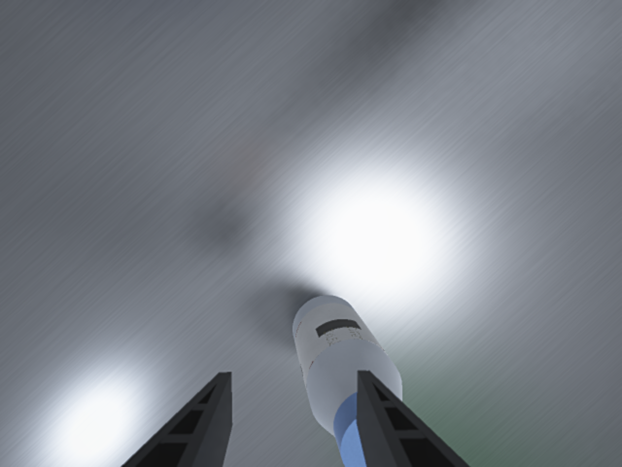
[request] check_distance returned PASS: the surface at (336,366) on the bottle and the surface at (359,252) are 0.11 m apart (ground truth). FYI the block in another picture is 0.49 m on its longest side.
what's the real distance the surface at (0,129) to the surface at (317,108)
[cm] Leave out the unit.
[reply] 20.4
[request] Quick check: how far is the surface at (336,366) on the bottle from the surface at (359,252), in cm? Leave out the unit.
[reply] 11
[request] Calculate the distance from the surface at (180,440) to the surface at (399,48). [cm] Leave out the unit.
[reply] 27
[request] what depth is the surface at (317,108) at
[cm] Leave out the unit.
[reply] 27
